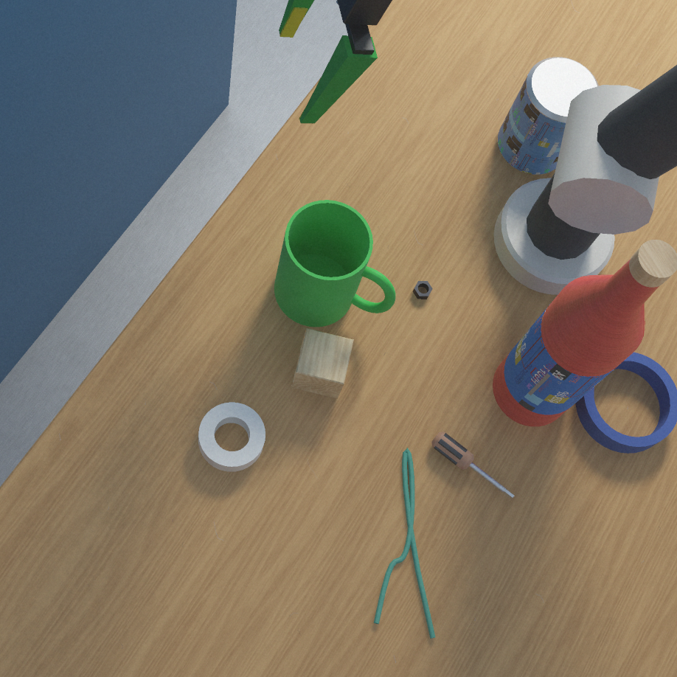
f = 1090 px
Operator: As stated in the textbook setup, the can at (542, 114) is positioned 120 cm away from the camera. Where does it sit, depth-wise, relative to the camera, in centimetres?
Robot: 120
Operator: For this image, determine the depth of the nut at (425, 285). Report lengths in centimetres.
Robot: 123.5
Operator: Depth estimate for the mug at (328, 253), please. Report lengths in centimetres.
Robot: 122.1
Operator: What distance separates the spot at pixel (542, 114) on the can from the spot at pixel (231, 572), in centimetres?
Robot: 59.3
